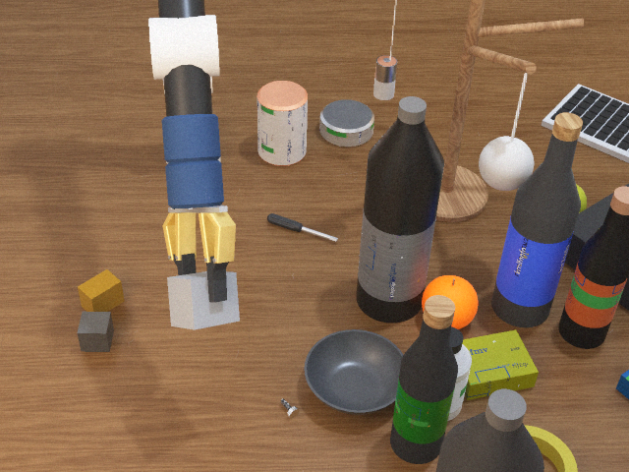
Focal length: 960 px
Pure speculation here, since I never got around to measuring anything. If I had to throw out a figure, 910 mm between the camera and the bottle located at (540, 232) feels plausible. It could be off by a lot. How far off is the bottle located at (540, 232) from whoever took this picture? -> 1118 mm
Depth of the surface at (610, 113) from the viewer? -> 1544 mm
